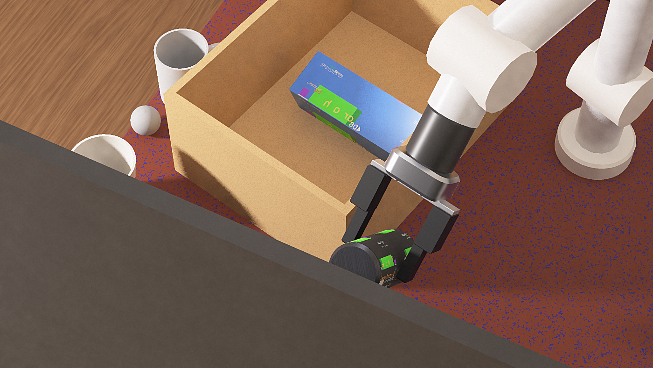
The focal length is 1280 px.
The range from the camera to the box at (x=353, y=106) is 1.768 m.
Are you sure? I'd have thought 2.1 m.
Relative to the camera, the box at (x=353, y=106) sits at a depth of 1.768 m.
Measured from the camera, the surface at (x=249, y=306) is 1.151 m away.
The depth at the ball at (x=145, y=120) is 1.796 m.
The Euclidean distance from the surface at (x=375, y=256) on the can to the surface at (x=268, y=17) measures 0.458 m.
